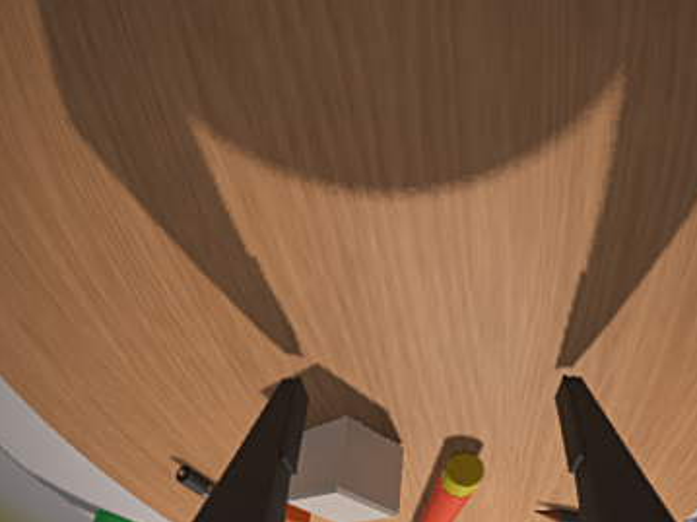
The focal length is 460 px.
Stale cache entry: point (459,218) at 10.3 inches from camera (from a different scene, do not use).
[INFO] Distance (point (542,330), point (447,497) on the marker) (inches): 3.5
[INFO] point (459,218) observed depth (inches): 3.6
